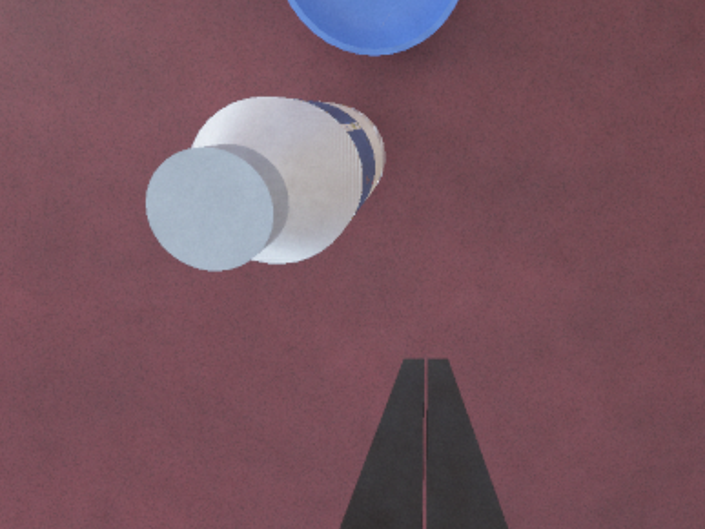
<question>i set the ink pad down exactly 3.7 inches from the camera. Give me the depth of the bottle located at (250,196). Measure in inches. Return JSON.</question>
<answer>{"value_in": 4.6}</answer>
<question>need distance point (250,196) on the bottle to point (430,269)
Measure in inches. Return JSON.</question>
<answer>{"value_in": 6.7}</answer>
